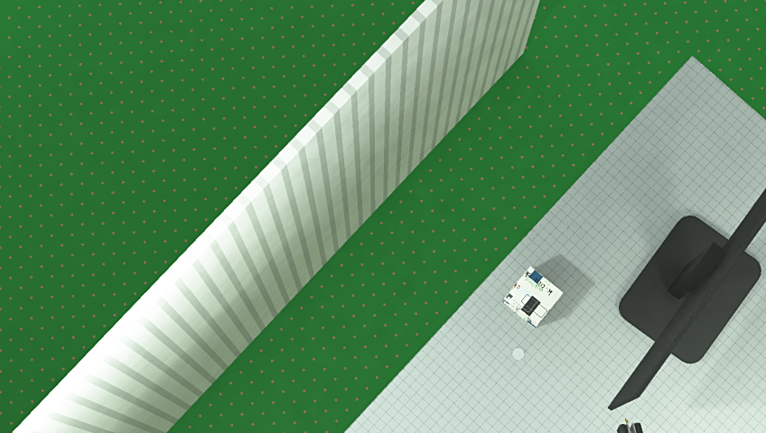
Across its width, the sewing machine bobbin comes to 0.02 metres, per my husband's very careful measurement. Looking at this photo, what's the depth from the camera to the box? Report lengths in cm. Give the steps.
Actual size ≈ 7.1 cm
Edge pixels: (516, 283), (549, 310)
Size in the image = √((549 − 516)² + (310 − 283)²) = 43 px
Focal length ≈ 1820 px
Distance from the camera = focal length × actual size ÷ size in the image = 1820 × 7.1 ÷ 43 = 300.5 cm
